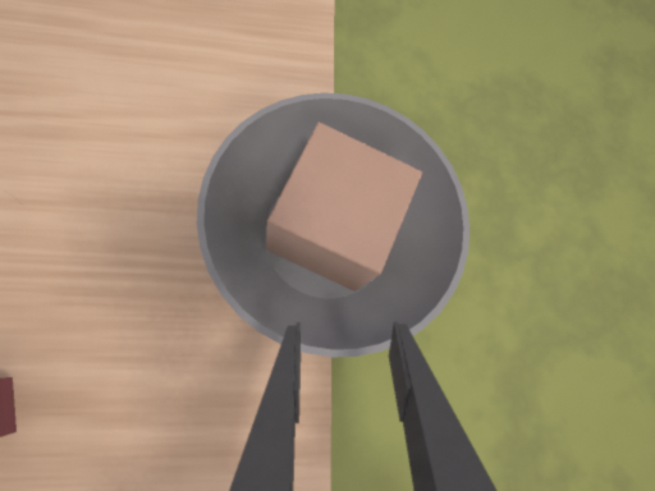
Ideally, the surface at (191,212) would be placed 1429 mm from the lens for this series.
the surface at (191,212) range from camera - 223 mm
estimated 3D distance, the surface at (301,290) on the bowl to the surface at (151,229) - 81 mm
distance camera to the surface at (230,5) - 257 mm
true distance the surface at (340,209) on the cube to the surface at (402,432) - 117 mm
